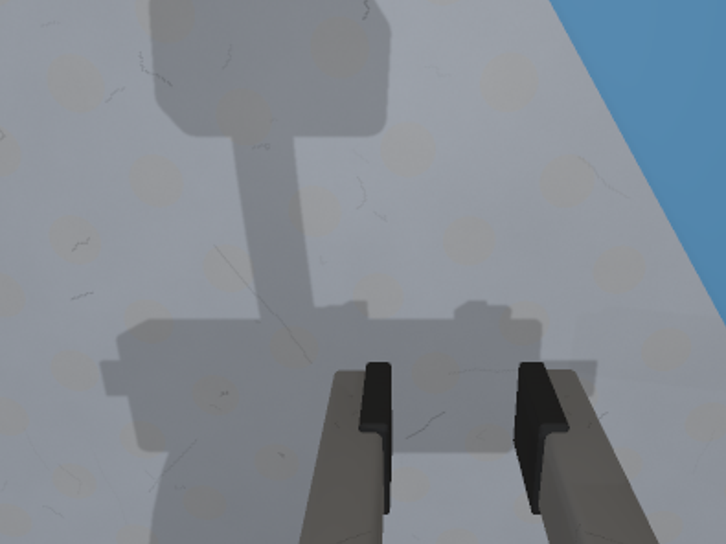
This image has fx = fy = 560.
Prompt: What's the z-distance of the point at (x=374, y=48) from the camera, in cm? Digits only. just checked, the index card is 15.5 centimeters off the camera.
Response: 13.3

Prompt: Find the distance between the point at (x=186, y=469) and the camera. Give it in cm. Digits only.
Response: 18.8

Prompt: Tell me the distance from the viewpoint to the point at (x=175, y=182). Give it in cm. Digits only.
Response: 15.1

